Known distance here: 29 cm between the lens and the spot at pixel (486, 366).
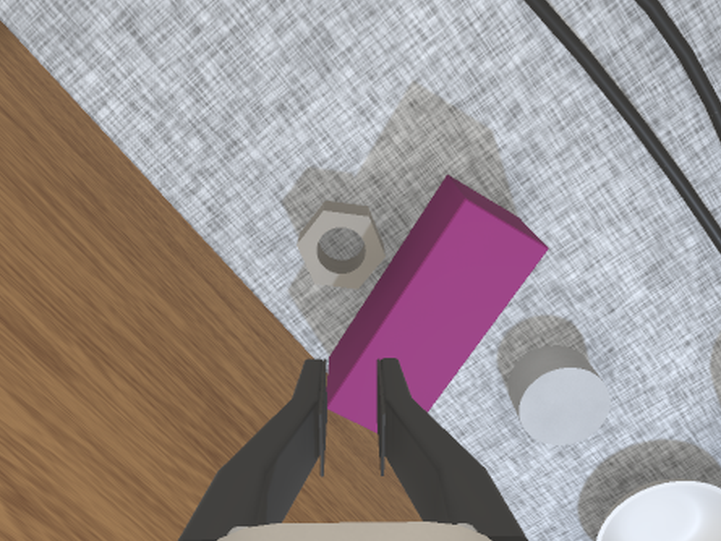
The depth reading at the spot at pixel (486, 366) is 29 cm.
